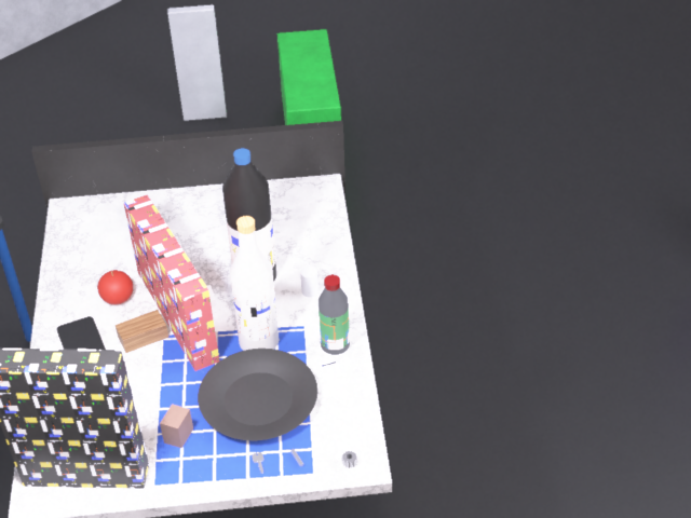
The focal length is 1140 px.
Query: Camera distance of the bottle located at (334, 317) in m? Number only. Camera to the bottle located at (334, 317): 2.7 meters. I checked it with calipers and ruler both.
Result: 2.7
